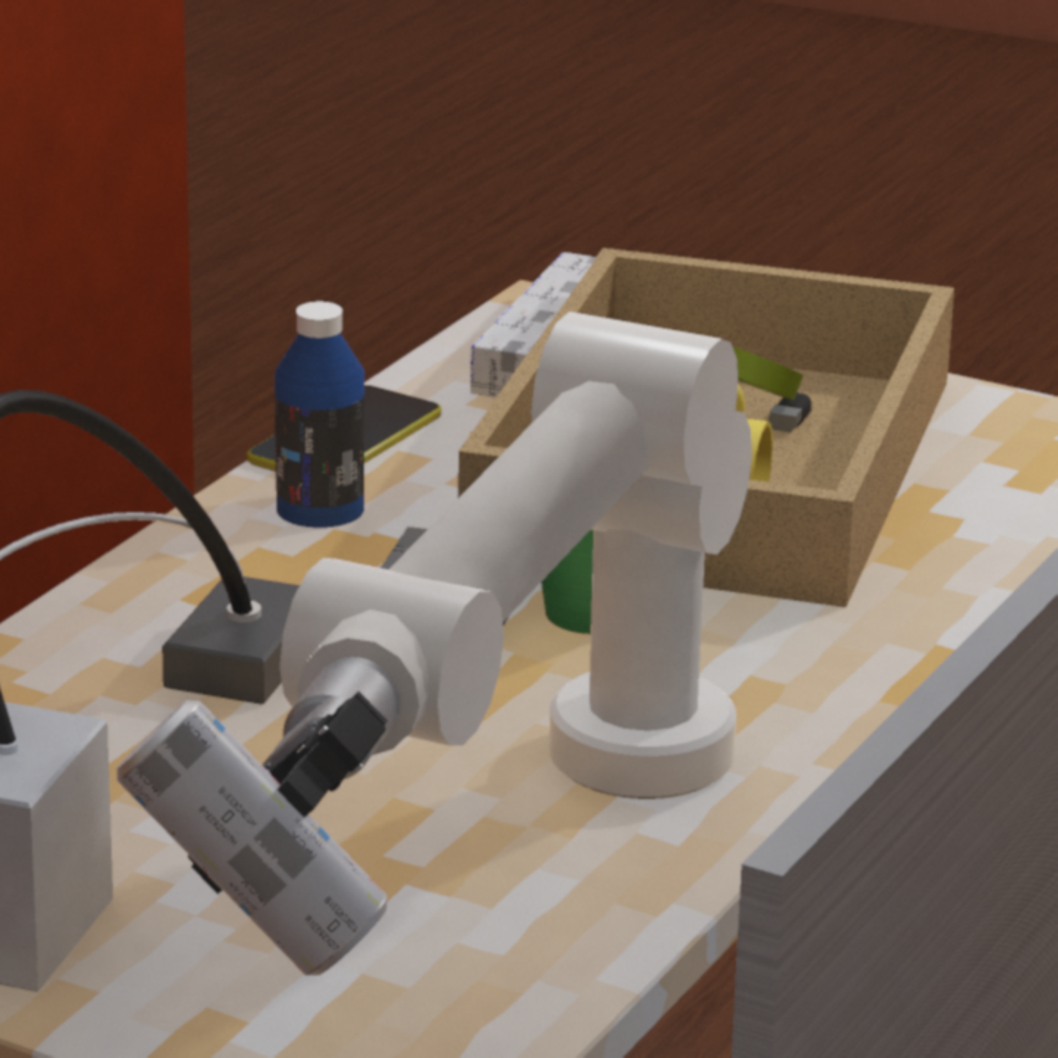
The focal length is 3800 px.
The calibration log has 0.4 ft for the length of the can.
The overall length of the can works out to 0.4 ft.
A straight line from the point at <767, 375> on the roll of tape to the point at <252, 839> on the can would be 3 ft long.
